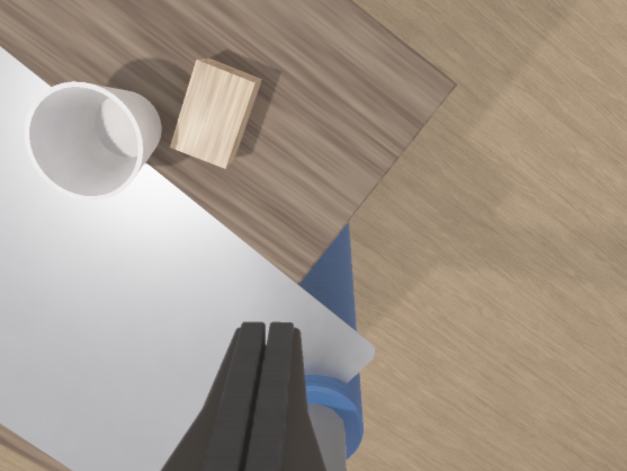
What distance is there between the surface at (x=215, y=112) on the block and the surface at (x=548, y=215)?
Close to 1078 mm.
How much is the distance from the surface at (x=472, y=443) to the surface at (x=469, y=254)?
551 mm or so.
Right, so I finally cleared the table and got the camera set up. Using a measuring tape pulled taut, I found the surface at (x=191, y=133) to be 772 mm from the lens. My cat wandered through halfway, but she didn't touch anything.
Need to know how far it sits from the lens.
The depth is 772 mm.
